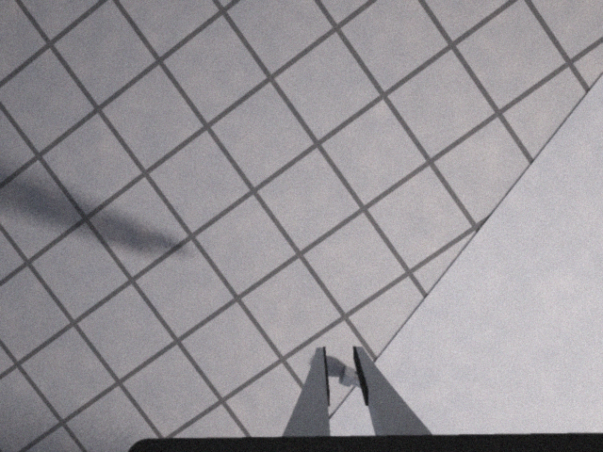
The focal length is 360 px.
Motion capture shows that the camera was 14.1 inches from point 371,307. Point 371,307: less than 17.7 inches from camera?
Yes
